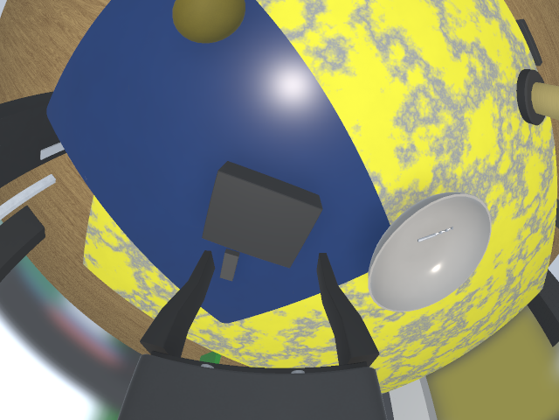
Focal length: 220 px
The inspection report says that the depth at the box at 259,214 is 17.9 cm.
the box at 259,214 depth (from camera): 17.9 cm
